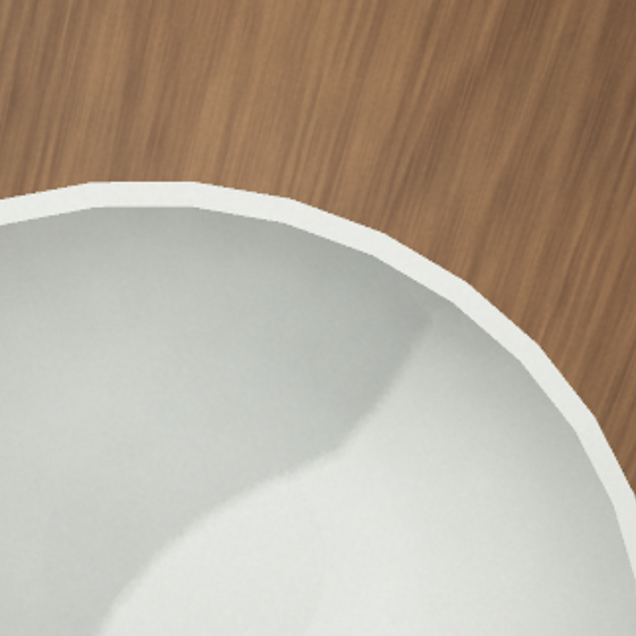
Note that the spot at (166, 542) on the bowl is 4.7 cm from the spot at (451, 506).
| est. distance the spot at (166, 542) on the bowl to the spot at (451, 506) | 4.7 cm |
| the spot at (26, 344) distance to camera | 10.5 cm |
